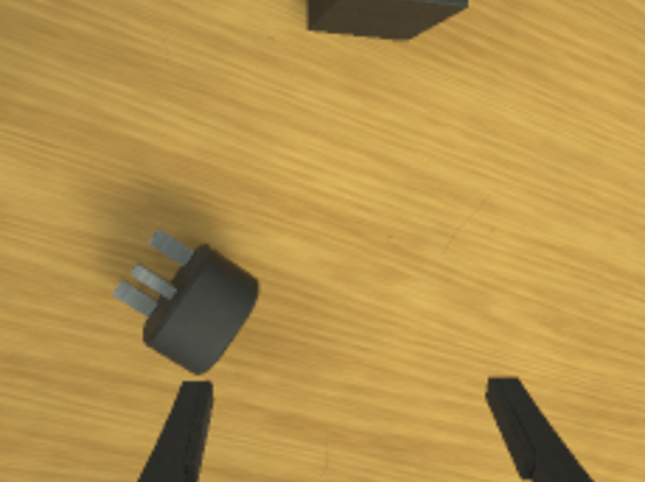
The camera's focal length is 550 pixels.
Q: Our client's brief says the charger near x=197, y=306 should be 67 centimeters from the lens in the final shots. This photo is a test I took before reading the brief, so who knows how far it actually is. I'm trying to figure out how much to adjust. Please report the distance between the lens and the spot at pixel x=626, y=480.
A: Around 29.1 centimeters.
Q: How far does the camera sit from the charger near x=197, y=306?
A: Around 17.4 centimeters.
